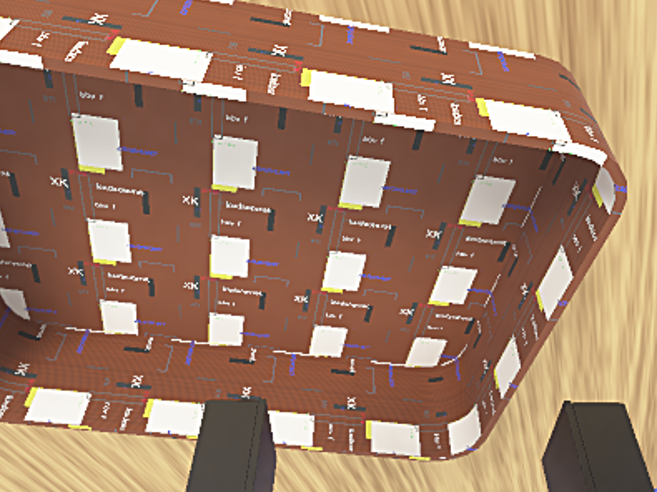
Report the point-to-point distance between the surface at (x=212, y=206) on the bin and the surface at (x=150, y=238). 1.3 inches
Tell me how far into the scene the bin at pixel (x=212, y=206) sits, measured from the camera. 10.3 inches
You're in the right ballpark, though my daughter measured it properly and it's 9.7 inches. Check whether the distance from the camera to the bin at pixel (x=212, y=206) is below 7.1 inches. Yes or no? No
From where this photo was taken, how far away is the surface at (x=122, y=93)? 8.5 inches
